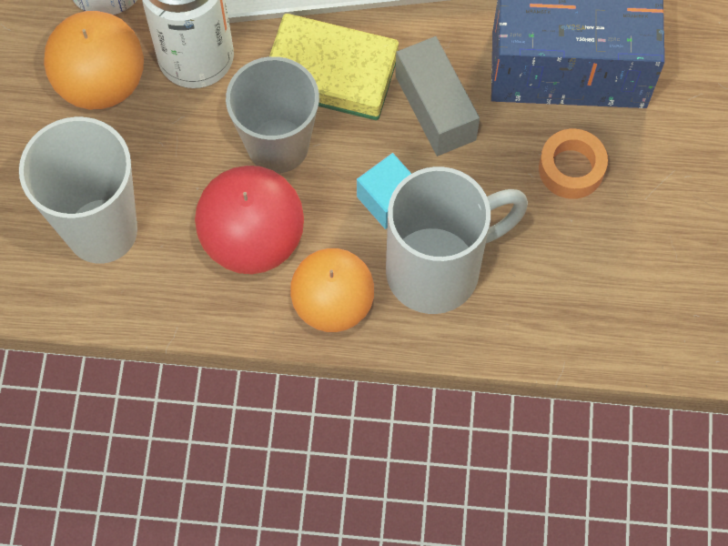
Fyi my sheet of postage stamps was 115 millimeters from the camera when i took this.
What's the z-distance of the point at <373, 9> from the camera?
It's about 1189 millimeters away.
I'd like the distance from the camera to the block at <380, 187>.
The block at <380, 187> sits about 1094 millimeters away.
